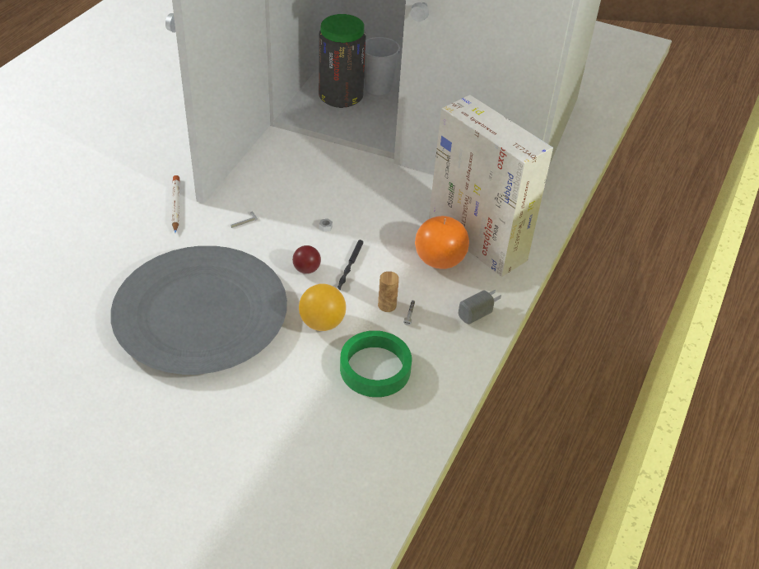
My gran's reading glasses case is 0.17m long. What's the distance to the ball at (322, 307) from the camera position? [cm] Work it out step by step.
True span ≈ 6.4 cm
Endpoints: (305, 324), (339, 290)
Apparent span = √((339 − 305)² + (324 − 290)²) = 48 px
Focal length ≈ 900 px
Depth = focal length × true span ÷ apparent span = 900 × 6.4 ÷ 48 = 120.0 cm
